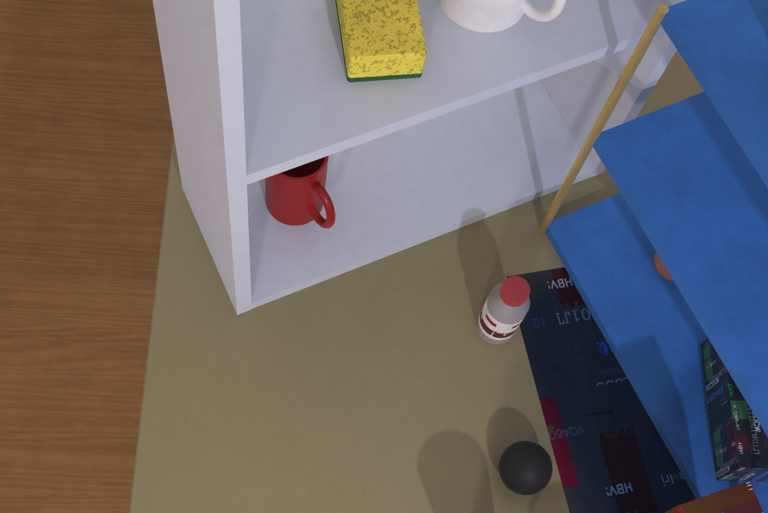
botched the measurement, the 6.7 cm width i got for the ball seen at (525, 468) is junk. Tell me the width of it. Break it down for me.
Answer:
Distance from the camera ≈ 114.6 cm
Endpoints: (498, 468), (552, 468)
Size in pixels = 552 - 498 = 54 px
Focal length ≈ 1100 px
Physical size = distance from the camera × size in pixels / focal length = 114.6 × 54 / 1100 = 5.6 cm
